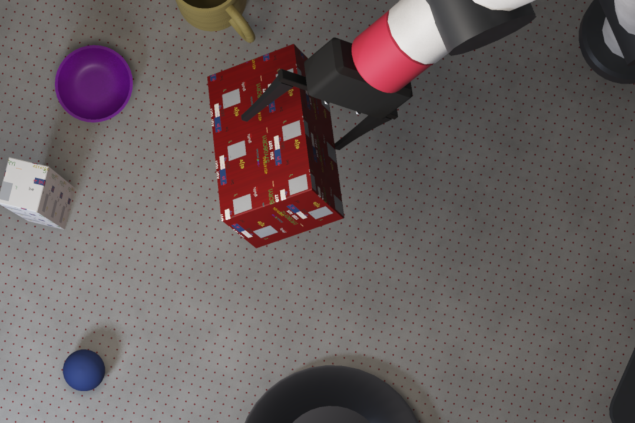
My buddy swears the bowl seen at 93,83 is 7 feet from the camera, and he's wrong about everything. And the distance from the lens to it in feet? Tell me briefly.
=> About 6.5 feet from the camera.
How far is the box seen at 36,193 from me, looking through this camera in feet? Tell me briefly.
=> 5.9 feet from the camera.
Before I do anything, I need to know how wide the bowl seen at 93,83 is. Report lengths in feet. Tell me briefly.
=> About 0.3 feet.
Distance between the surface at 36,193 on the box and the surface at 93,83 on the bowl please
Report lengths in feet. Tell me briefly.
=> Looks like 0.7 feet.
